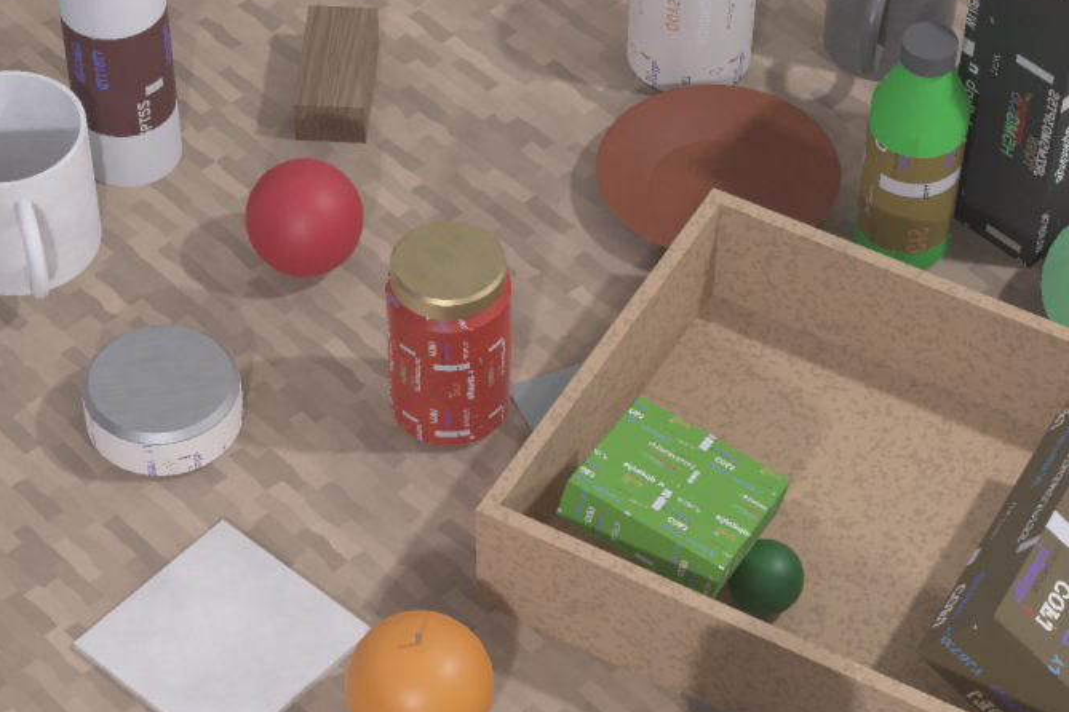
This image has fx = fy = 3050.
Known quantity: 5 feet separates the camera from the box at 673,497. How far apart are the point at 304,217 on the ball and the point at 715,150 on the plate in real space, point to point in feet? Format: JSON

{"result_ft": 0.9}

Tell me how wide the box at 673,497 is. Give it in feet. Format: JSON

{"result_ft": 0.3}

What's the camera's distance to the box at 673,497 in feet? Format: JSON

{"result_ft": 5}

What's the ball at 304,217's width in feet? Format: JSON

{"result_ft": 0.2}

